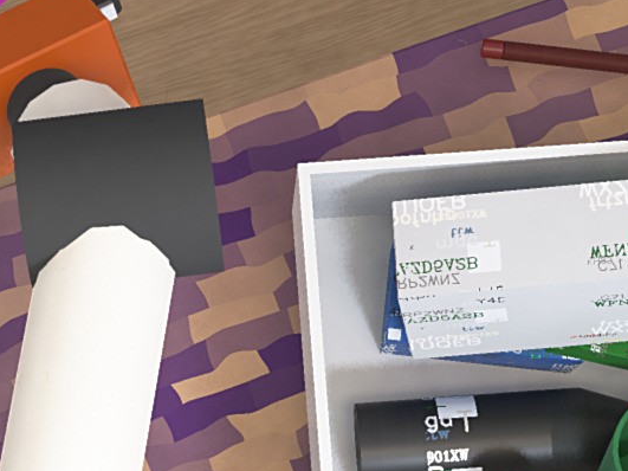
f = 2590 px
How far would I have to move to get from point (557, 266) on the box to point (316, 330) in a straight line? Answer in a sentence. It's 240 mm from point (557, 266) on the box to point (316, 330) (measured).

The direct distance between point (557, 266) on the box and point (316, 330) works out to 240 mm.

